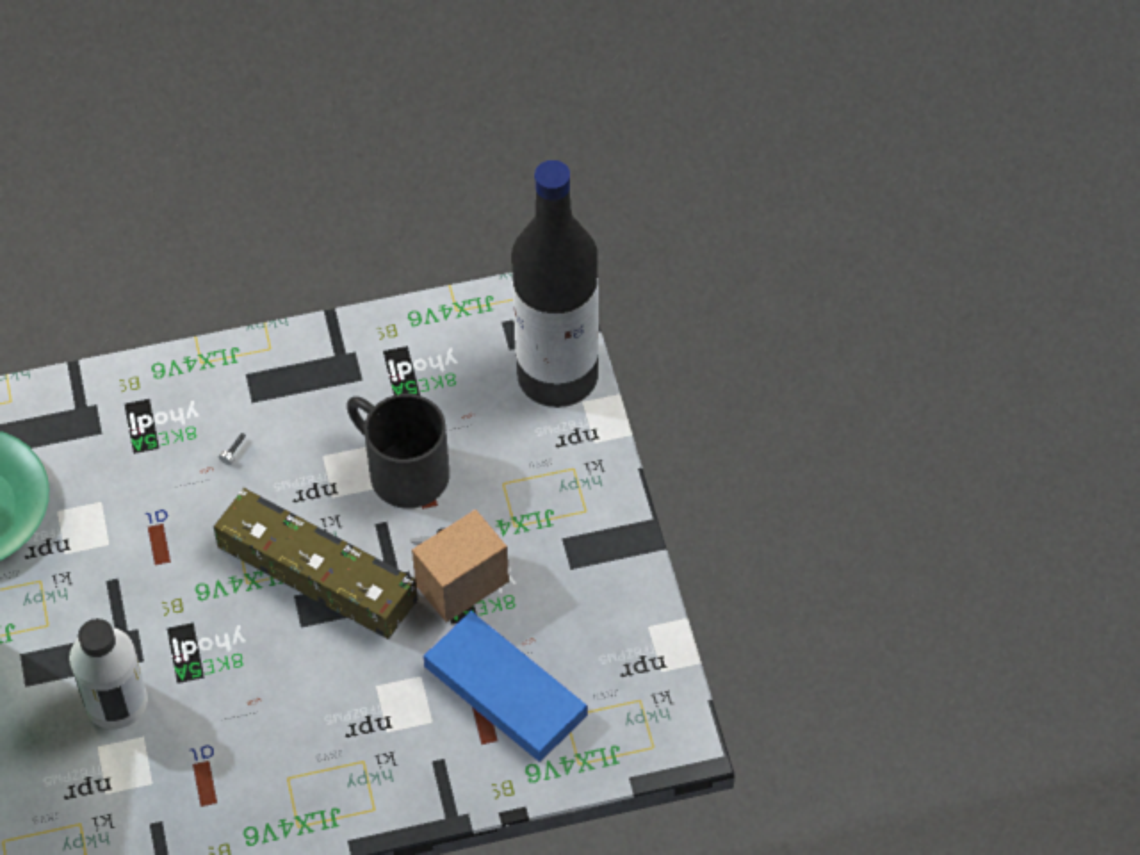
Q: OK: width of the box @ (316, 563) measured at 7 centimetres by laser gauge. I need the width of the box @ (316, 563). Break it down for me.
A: True size ~ 7.0 cm, as given
So the width is 7.0 cm.
